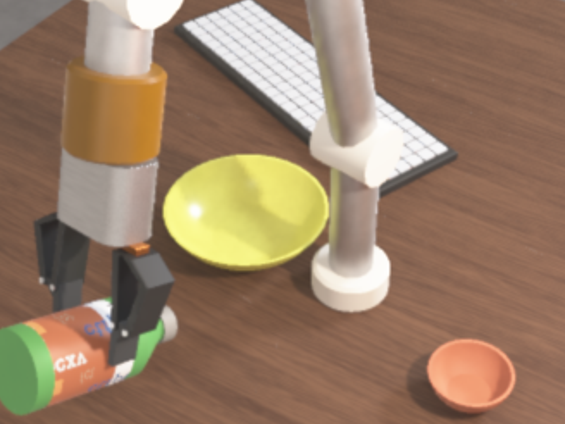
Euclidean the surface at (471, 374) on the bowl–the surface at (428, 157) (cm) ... 32.1
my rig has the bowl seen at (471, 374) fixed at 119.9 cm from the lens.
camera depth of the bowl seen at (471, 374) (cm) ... 119.9
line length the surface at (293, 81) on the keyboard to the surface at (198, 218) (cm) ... 27.4
